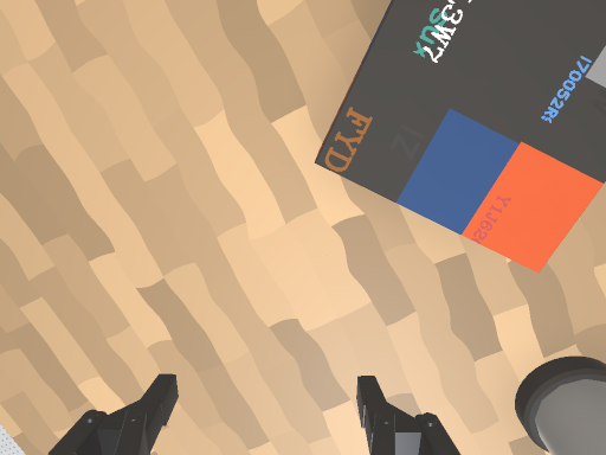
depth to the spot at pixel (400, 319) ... 32.5 centimeters
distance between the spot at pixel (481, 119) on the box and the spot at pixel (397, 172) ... 4.9 centimeters
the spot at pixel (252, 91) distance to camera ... 28.2 centimeters
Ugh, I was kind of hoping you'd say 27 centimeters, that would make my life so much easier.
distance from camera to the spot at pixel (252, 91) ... 28.2 centimeters
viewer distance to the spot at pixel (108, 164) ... 30.5 centimeters
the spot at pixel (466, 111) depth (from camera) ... 19.5 centimeters
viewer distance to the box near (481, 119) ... 19.6 centimeters
